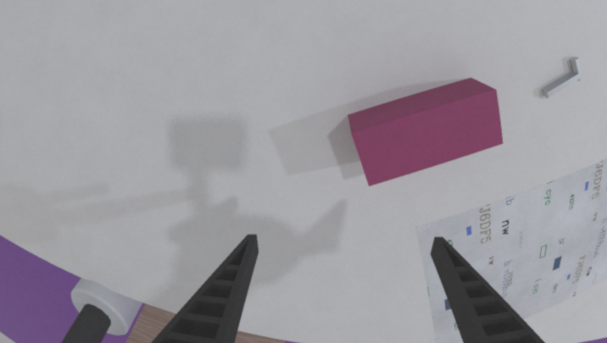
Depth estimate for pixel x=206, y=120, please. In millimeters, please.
216 mm
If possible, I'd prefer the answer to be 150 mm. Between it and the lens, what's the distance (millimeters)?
216 mm
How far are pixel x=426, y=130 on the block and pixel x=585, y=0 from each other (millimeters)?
179 mm
